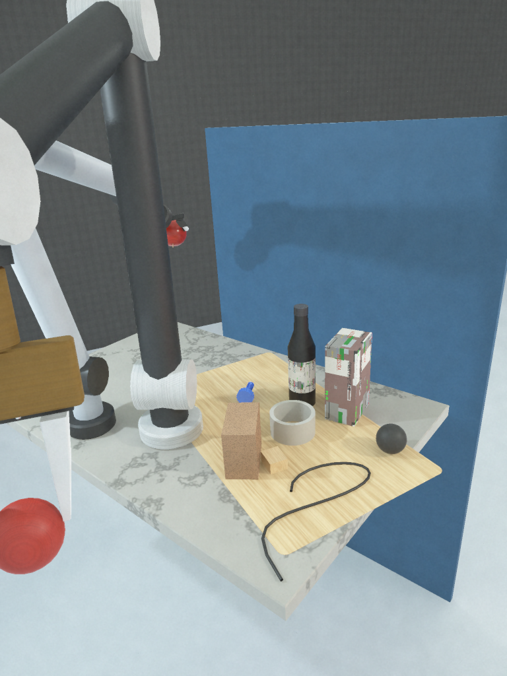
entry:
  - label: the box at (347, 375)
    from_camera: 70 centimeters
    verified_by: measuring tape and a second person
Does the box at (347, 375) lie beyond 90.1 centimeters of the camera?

No

